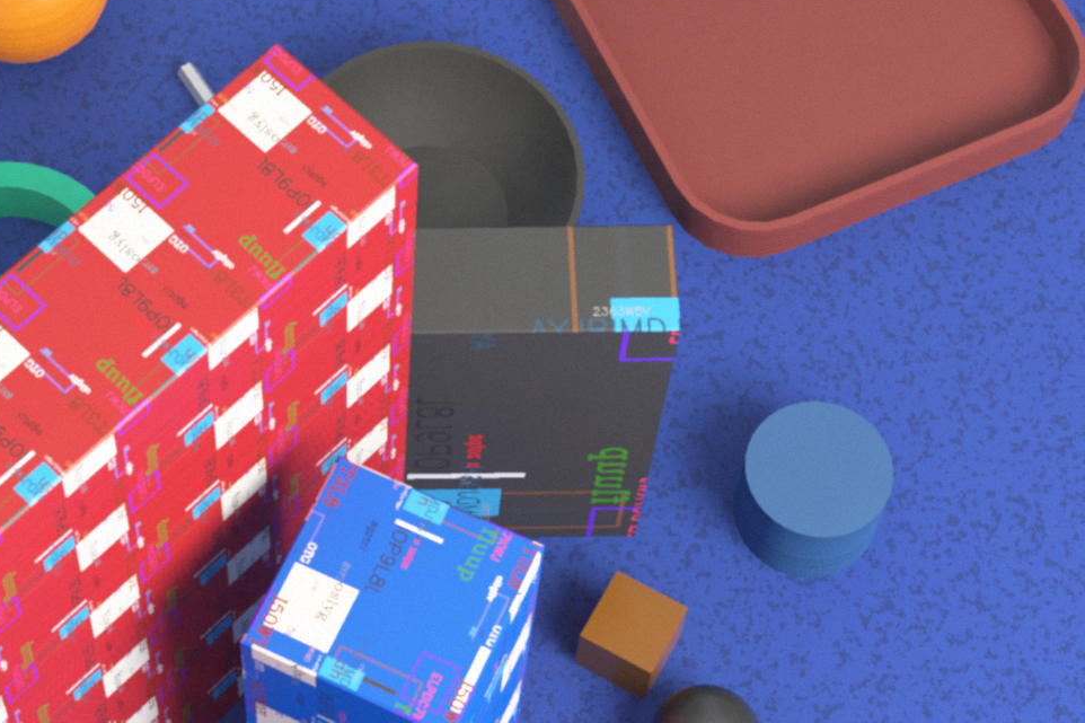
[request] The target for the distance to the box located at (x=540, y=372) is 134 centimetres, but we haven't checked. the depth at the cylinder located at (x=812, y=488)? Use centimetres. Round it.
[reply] 110 centimetres or so.
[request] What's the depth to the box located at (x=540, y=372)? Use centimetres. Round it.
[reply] Around 101 centimetres.
